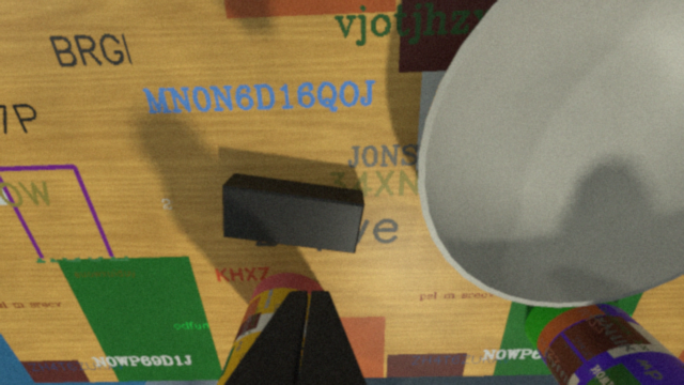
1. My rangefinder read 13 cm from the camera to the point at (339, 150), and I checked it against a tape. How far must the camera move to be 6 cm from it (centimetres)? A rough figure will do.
7 cm
